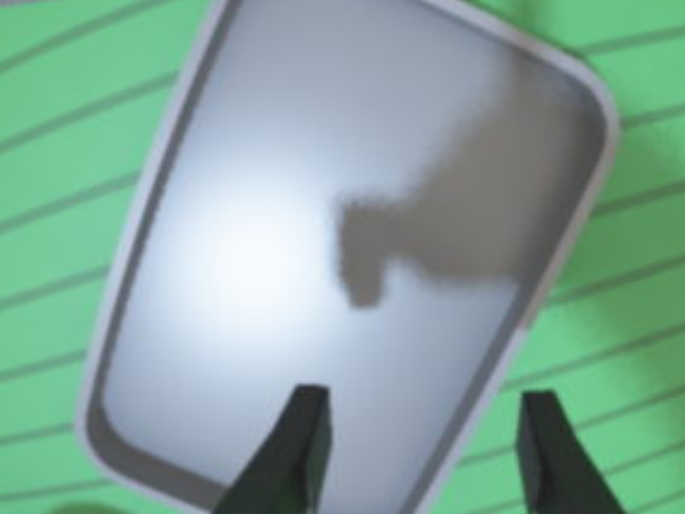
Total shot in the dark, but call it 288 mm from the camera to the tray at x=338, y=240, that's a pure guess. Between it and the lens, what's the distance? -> 239 mm.
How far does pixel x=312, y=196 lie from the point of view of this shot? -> 235 mm.
